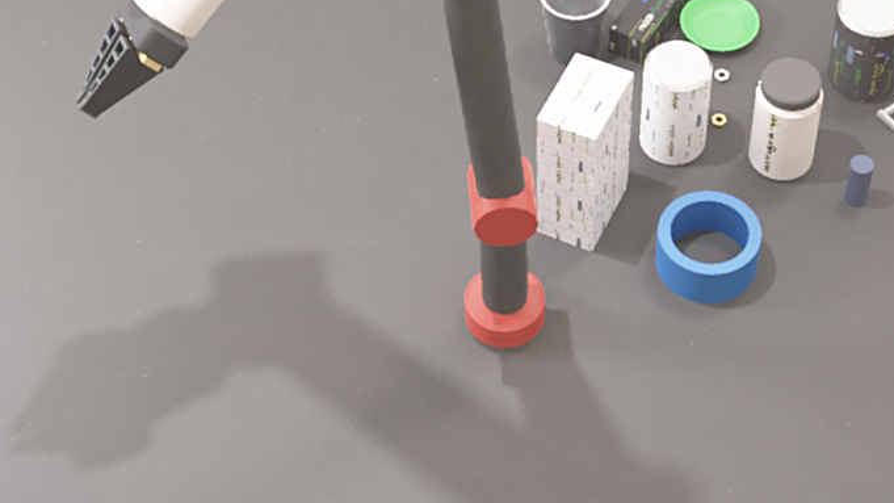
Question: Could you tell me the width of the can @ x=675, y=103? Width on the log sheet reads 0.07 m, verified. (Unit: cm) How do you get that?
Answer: True size ≈ 7.0 cm (your figure)
So the width is 7.0 cm.
